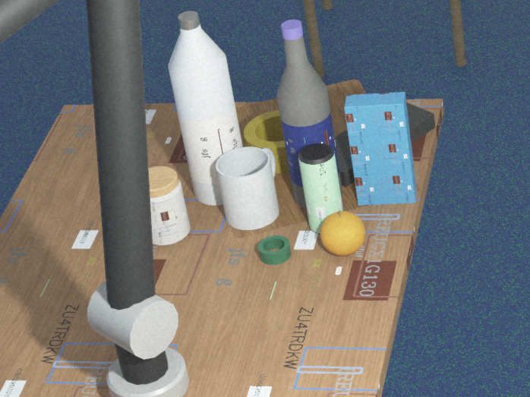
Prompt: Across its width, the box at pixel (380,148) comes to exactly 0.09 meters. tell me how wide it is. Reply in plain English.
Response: The box at pixel (380,148) measures 0.09 meters across.

